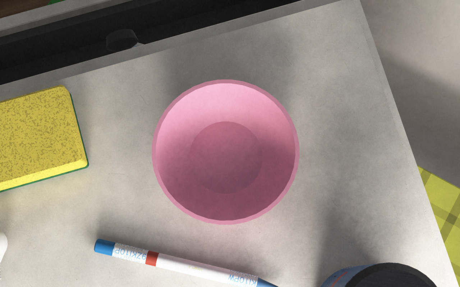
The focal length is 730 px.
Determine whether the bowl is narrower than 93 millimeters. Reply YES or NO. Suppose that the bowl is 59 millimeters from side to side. YES
